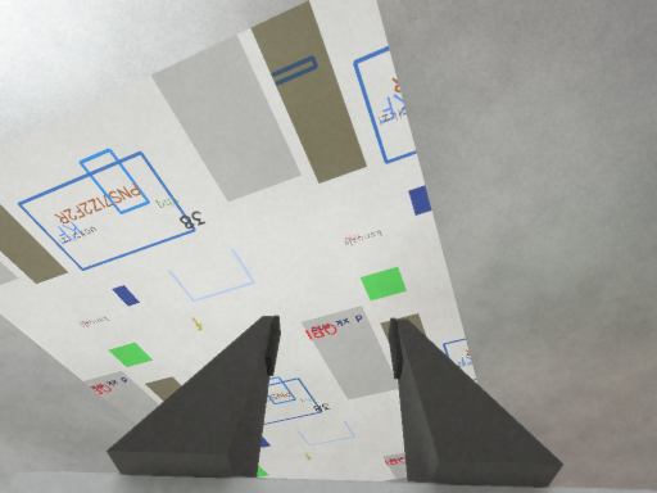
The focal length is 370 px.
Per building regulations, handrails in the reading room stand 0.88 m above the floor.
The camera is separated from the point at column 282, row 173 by 0.139 m.
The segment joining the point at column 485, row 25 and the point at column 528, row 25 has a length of 0.013 m.
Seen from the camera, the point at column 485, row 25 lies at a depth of 0.111 m.
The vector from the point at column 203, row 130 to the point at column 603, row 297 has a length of 0.188 m.
